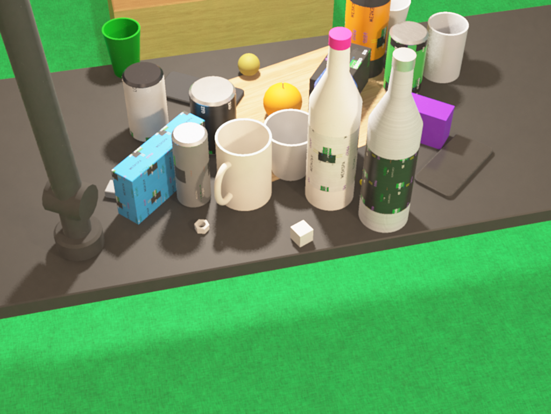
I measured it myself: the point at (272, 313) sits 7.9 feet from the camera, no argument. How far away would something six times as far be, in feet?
Going by the figure you gave, it's 47.4 feet.
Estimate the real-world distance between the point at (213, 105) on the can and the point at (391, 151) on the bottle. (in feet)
Straight line: 1 foot.
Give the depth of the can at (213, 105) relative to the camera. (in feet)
The camera is 4.6 feet from the can at (213, 105).
